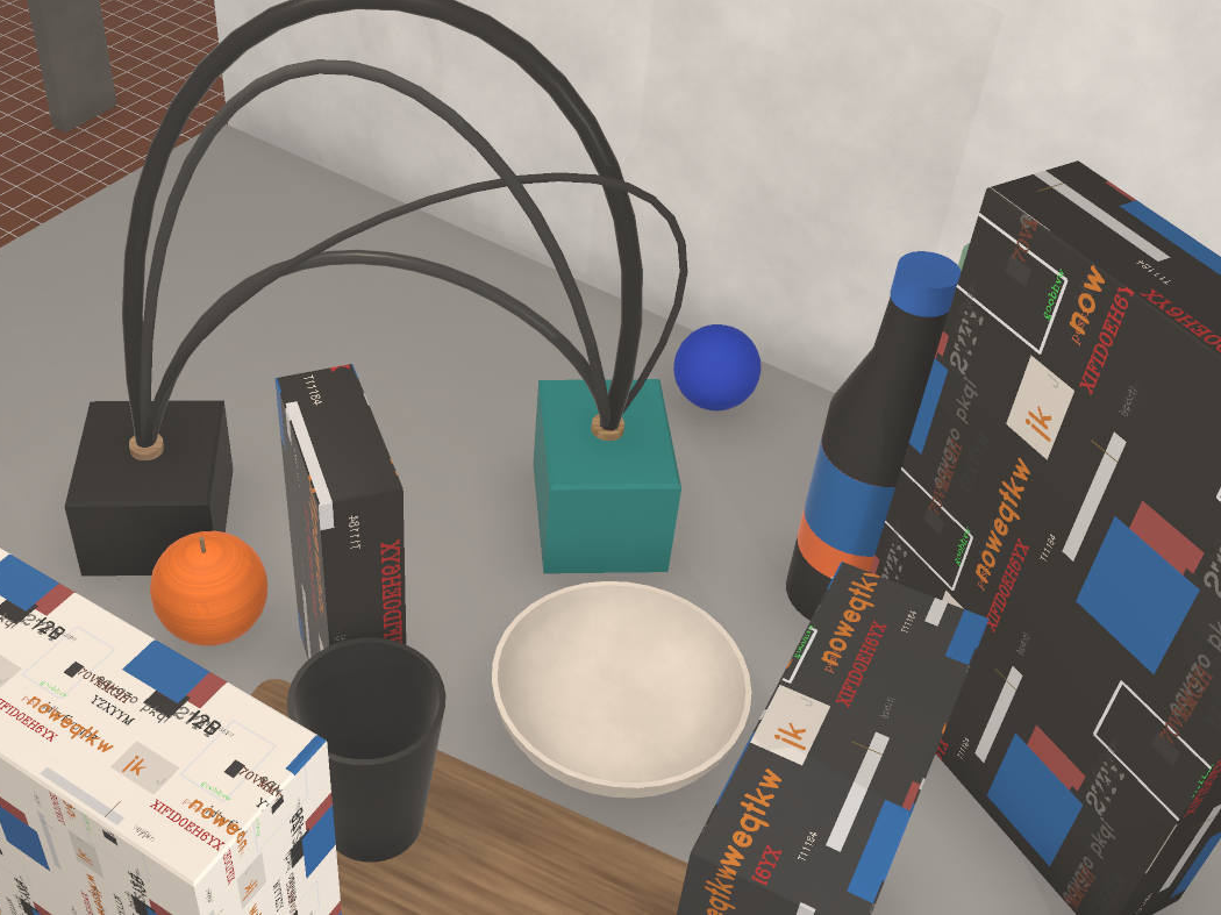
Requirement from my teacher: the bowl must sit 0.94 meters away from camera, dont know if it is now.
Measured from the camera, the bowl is 0.79 meters away.
